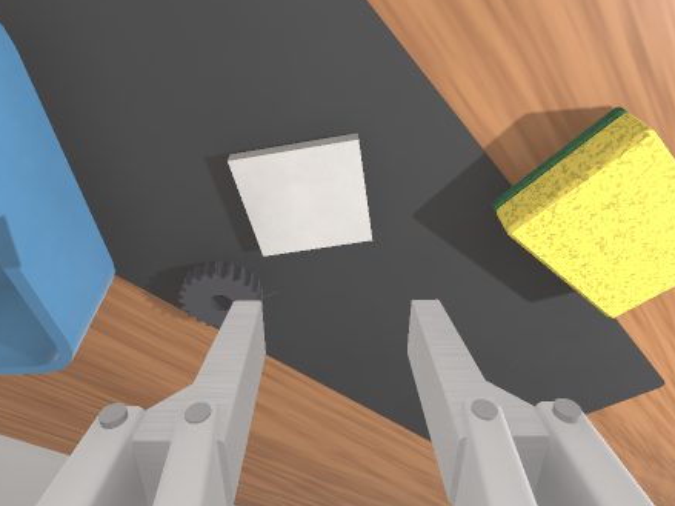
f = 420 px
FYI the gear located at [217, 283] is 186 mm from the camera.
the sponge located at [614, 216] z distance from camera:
155 mm.
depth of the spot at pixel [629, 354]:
255 mm.
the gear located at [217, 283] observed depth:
186 mm.
